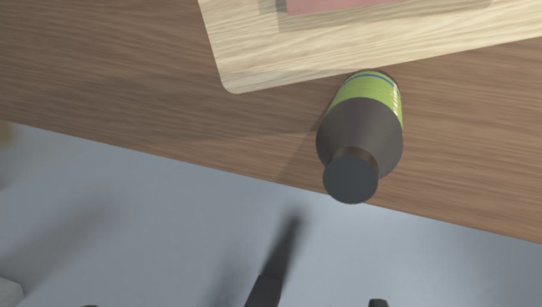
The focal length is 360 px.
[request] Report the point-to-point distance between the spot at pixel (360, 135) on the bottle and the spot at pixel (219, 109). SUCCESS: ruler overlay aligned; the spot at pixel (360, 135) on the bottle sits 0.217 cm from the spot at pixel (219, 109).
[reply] It looks closer to 0.217 meters, so I'd double-check that 0.217 cm.
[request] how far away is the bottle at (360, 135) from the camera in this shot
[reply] 0.215 meters from the camera.
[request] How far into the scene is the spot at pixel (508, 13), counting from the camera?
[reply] It's 0.287 meters away.
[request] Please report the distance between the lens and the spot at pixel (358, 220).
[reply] About 1.324 meters.
